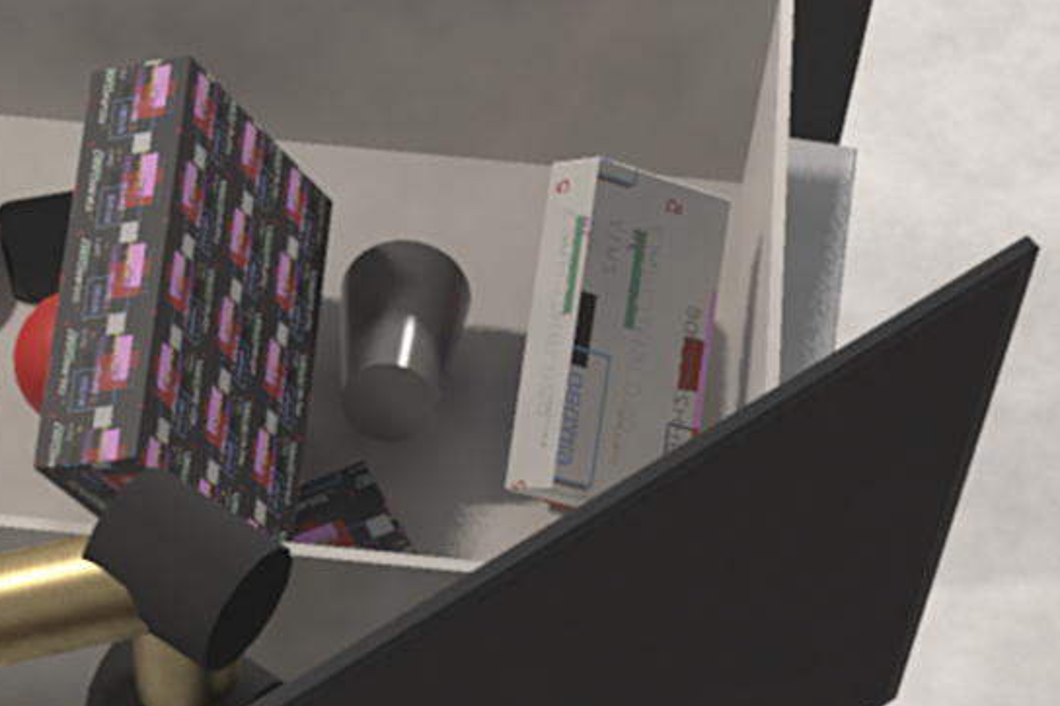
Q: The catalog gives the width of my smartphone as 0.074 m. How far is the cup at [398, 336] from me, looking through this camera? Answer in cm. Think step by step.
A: Real size ≈ 6.3 cm
Edges: (341, 341), (458, 341)
Apparent size = 458 − 341 = 117 px
Focal length ≈ 3490 px
Depth = focal length × real size ÷ apparent size = 3490 × 6.3 ÷ 117 = 187.9 cm
